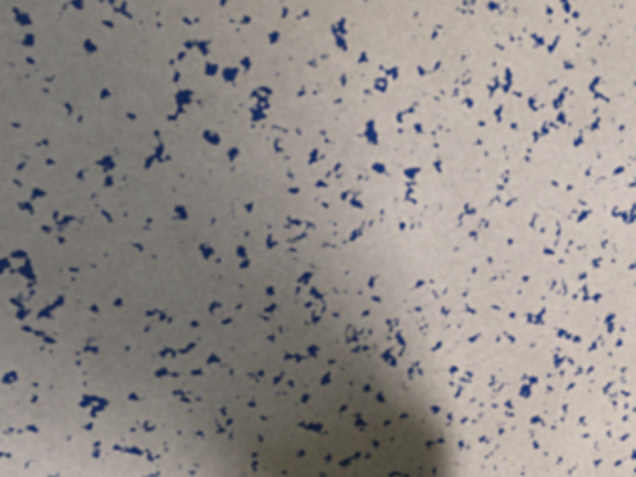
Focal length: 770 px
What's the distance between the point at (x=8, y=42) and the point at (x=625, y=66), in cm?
Approximately 6.6 centimeters.
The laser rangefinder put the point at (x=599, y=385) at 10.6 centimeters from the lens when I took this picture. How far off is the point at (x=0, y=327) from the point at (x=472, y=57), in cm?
Approximately 5.7 centimeters.
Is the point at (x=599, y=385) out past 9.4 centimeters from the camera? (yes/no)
Yes.
